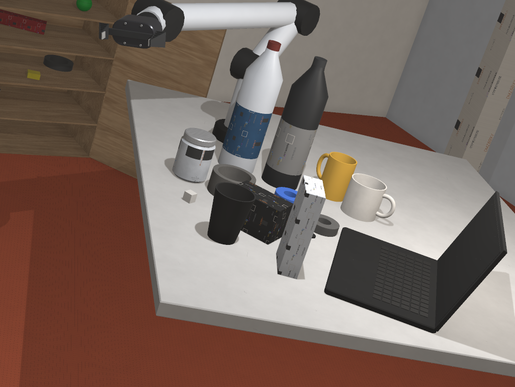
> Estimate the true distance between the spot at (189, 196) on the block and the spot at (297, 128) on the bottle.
Straight line: 0.33 m.
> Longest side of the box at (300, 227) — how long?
My estimate is 0.19 m.
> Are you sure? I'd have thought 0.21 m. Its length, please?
Maybe 0.19 m.
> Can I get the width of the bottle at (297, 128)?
Around 0.09 m, I'd say.
